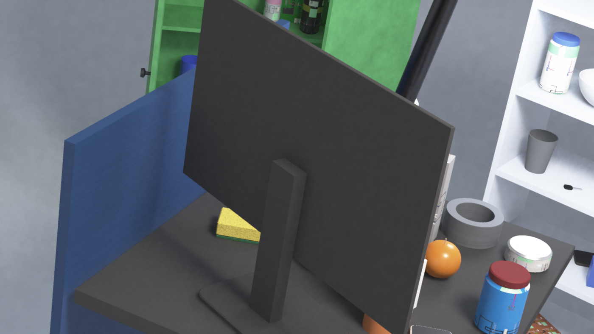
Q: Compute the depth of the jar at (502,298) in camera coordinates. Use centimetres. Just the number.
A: 202
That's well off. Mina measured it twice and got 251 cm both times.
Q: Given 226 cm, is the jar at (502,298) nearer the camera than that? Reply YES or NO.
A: NO
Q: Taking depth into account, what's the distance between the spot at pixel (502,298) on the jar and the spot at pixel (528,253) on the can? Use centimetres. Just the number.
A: 33
